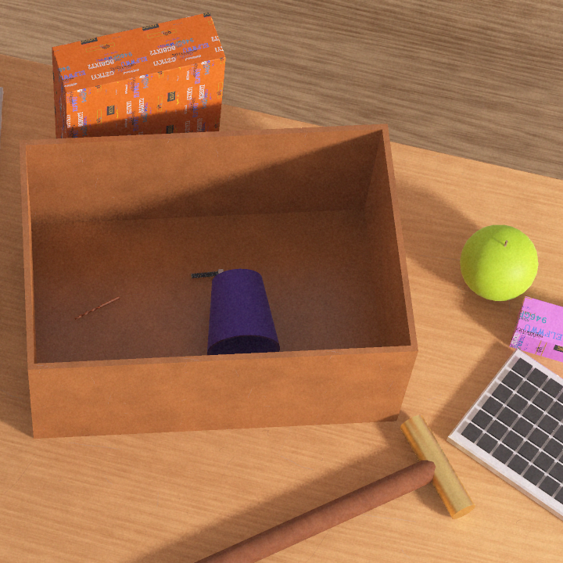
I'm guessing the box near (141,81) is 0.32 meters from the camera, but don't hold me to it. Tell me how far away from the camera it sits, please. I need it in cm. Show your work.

True span ≈ 17.6 cm
Endpoints: (53, 79), (224, 71)
Apparent span = √((224 − 53)² + (79 − 71)²) = 171 px
Focal length ≈ 2040 px
Distance = focal length × true span ÷ apparent span = 2040 × 17.6 ÷ 171 = 210.0 cm
